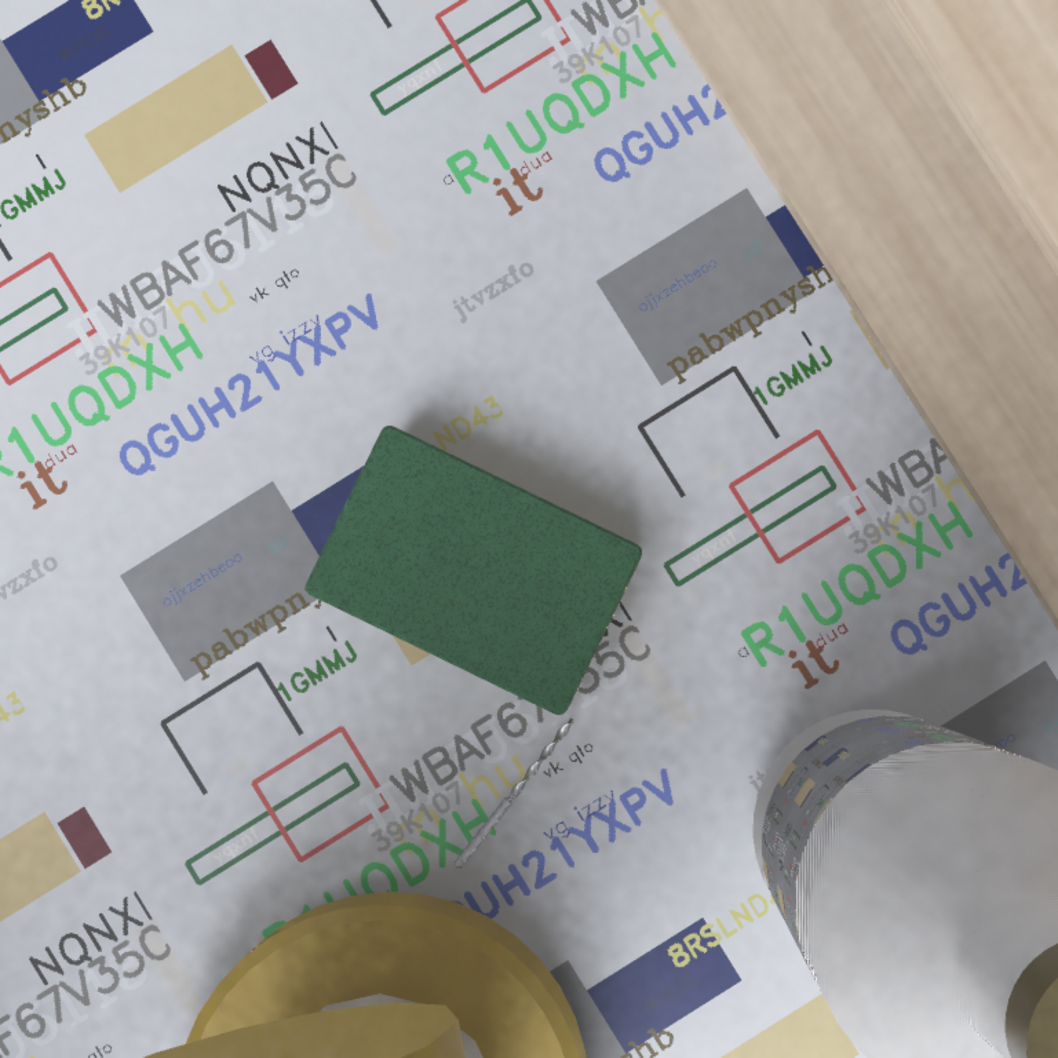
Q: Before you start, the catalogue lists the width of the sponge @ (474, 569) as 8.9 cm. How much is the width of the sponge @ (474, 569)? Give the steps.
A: Real size = 8.9 cm (your figure)
There's nothing to calculate: the width is 8.9 cm.
